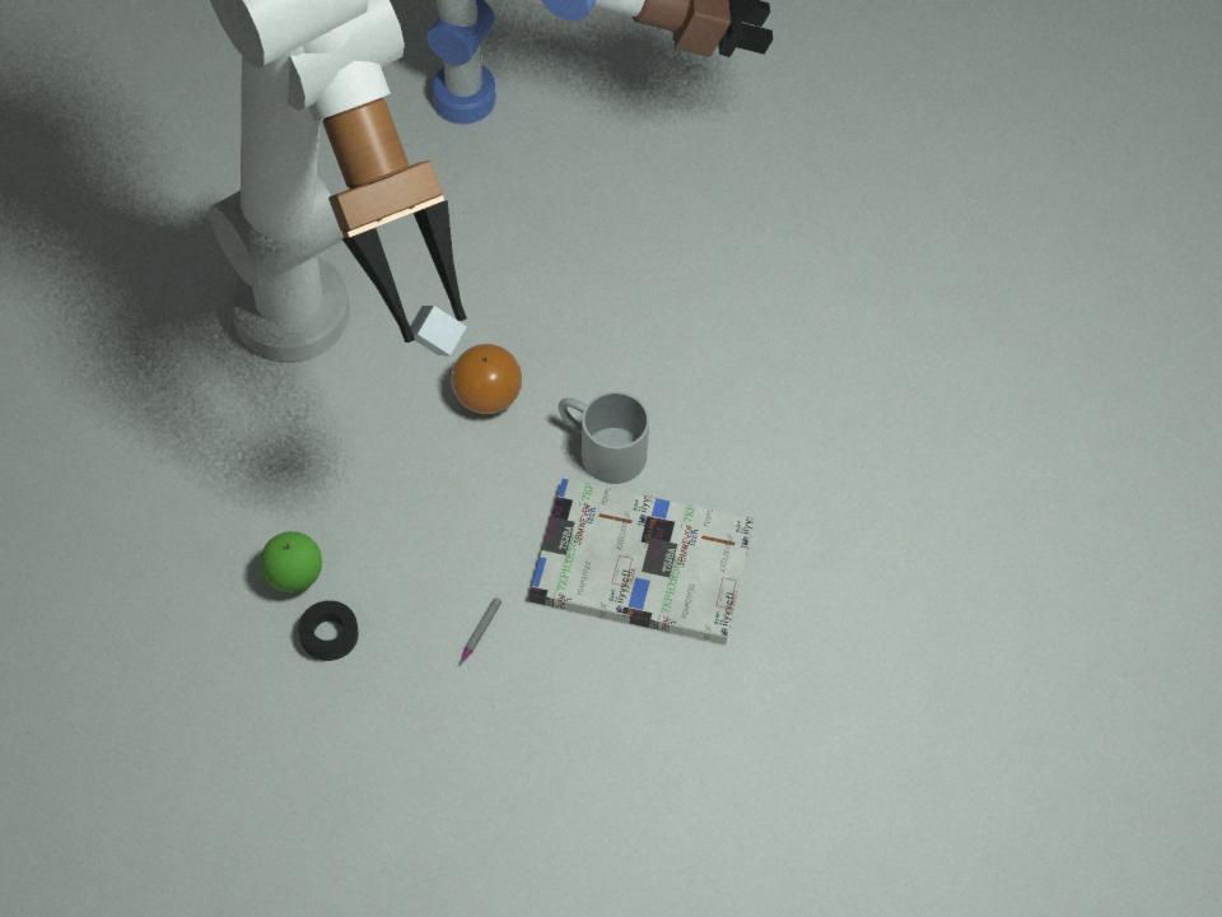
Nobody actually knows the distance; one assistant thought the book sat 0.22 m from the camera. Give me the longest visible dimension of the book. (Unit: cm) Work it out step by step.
Distance ≈ 249.1 cm
Opposite edges: (545, 539), (739, 581)
Span in pixels = sqrt((739 - 545)^2 + (581 - 539)^2) = 198 px
Focal length ≈ 2320 px
Actual span = distance * span in pixels / focal length = 249.1 * 198 / 2320 = 21.3 cm
